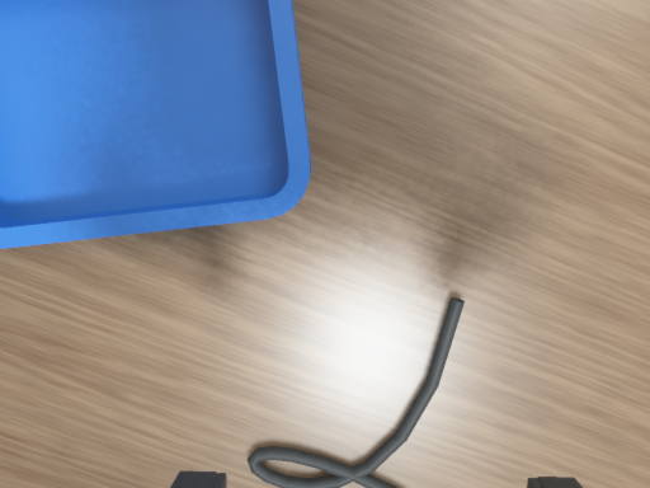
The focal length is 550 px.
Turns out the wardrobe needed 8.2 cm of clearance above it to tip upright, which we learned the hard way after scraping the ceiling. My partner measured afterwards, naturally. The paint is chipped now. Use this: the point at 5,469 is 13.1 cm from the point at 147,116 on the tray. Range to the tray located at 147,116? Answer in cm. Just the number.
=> 15.9
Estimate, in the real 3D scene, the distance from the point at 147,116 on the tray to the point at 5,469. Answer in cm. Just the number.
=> 13.1
